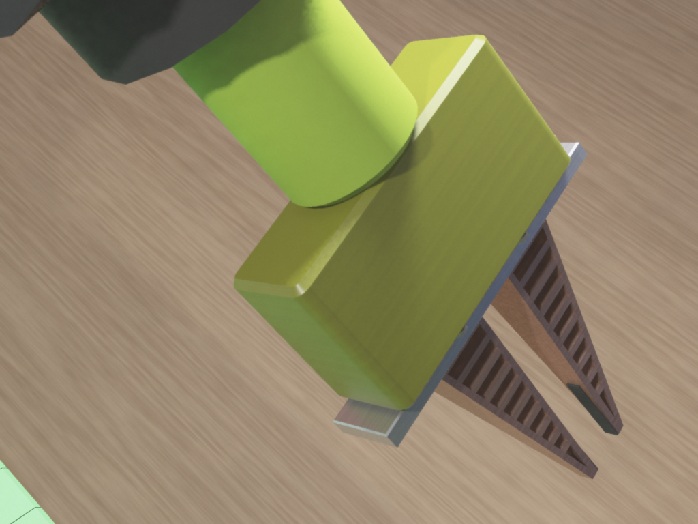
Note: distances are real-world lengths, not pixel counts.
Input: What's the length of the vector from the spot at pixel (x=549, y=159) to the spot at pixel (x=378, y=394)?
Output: Around 85mm.
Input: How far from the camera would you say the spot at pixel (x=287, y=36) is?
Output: Around 302mm.
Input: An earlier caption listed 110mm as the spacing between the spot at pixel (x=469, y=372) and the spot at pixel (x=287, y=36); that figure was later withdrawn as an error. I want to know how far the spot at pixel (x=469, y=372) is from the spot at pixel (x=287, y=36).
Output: Around 114mm.
